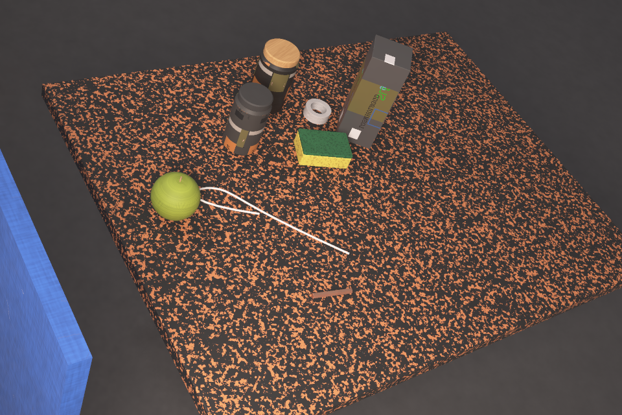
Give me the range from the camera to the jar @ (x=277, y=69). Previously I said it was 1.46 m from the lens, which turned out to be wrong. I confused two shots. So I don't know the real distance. I'd say 1.44 m.
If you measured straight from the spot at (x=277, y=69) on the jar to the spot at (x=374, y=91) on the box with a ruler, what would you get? It's about 0.18 m.
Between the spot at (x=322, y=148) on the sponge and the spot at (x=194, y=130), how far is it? Straight line: 0.23 m.
